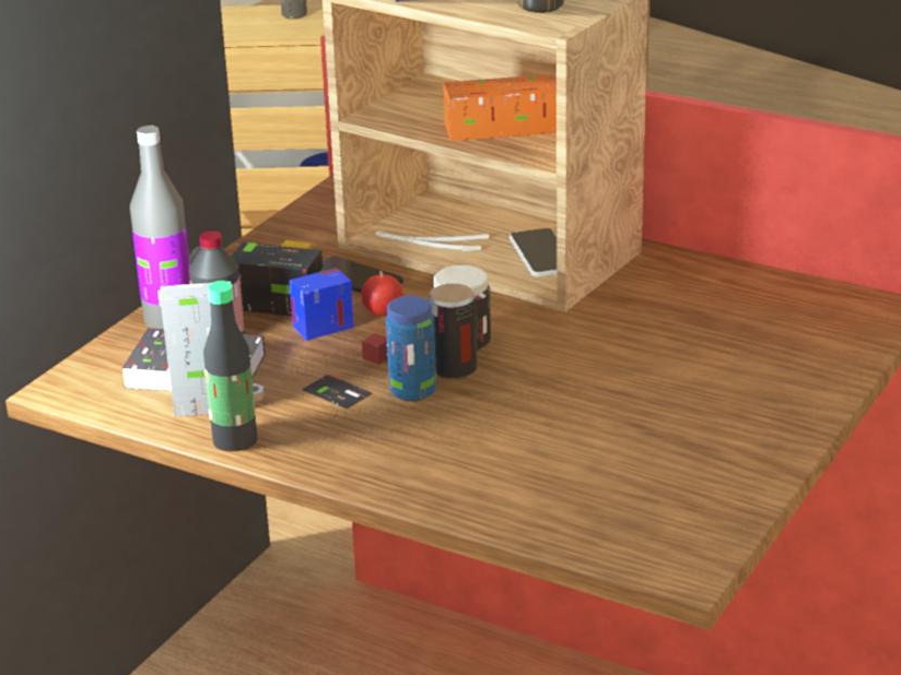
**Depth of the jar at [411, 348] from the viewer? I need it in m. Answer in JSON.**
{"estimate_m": 2.64}

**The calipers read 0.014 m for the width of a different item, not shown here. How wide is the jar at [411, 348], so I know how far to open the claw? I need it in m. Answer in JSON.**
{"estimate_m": 0.06}

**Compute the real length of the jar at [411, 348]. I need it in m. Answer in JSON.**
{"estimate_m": 0.14}

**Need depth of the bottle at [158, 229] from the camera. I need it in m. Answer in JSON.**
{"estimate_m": 2.8}

